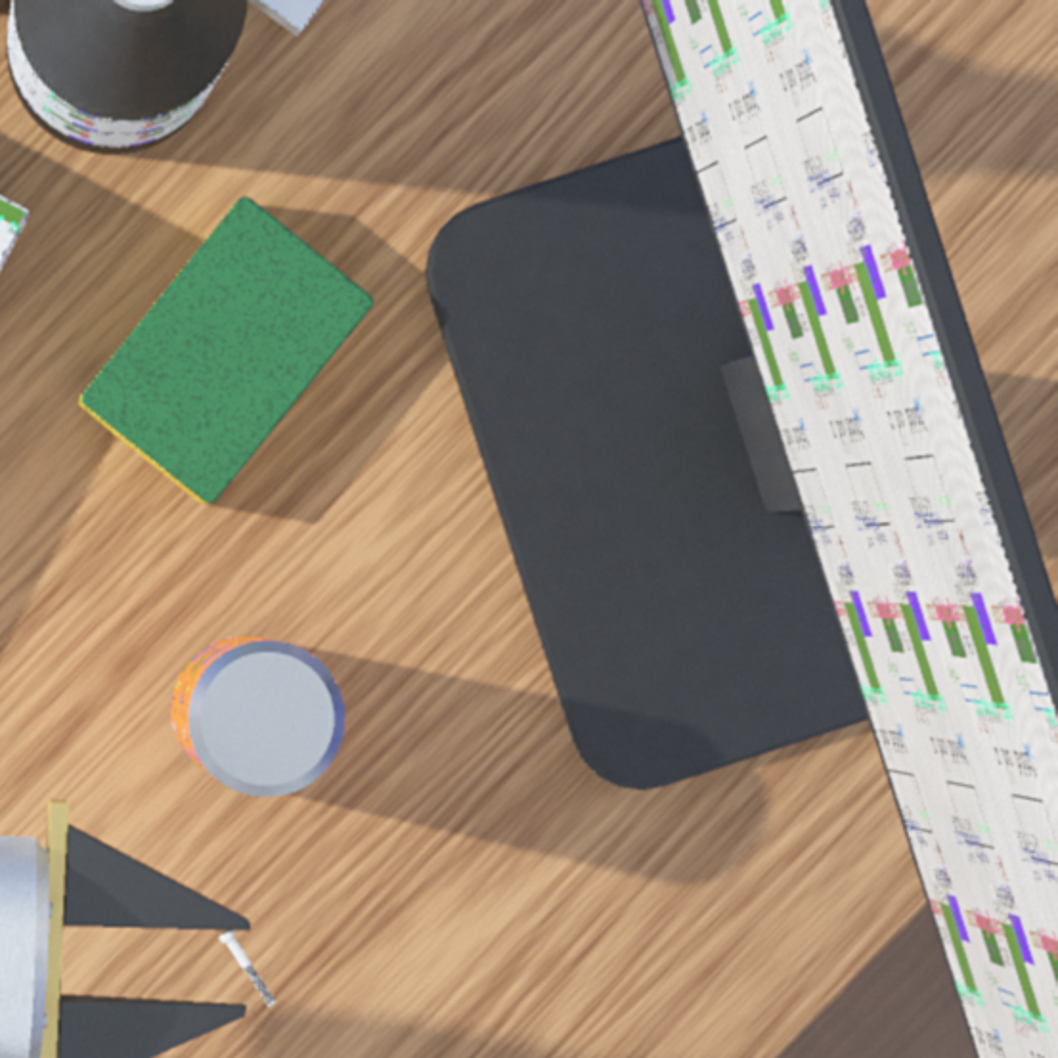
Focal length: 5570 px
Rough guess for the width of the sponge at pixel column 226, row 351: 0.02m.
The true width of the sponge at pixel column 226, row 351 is 0.06m.
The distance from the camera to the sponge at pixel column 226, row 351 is 1.97m.
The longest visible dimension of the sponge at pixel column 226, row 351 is 0.09m.
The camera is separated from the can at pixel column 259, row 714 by 1.87m.
